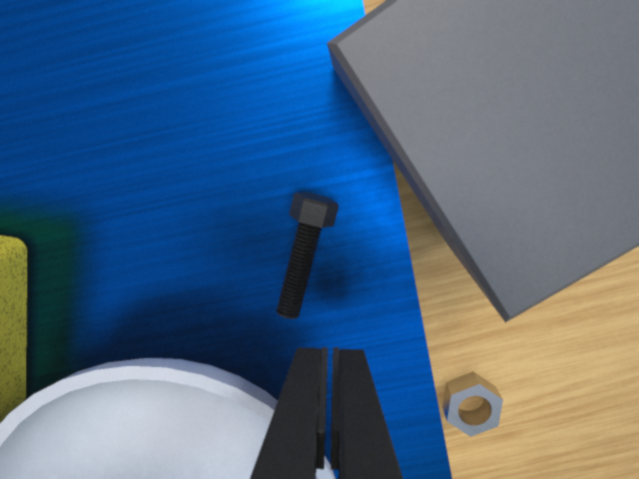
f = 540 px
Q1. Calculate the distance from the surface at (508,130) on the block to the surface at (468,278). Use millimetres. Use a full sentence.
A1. The direct distance between the surface at (508,130) on the block and the surface at (468,278) works out to 64 mm.

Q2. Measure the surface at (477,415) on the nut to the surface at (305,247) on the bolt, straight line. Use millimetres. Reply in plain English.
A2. Straight-line distance, the surface at (477,415) on the nut to the surface at (305,247) on the bolt: 63 mm.

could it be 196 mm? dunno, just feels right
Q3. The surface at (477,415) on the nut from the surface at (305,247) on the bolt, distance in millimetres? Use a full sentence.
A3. Measured in 3D, the distance from the surface at (477,415) on the nut to the surface at (305,247) on the bolt is 63 mm.

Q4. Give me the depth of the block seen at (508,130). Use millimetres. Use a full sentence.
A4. The camera depth at the block seen at (508,130) is 76 mm.

